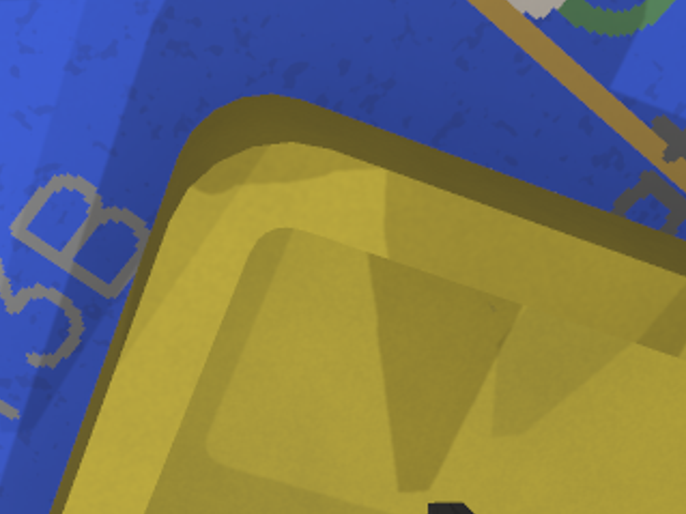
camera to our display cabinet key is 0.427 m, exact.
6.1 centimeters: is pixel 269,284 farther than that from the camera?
yes
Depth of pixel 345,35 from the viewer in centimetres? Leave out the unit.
8.9
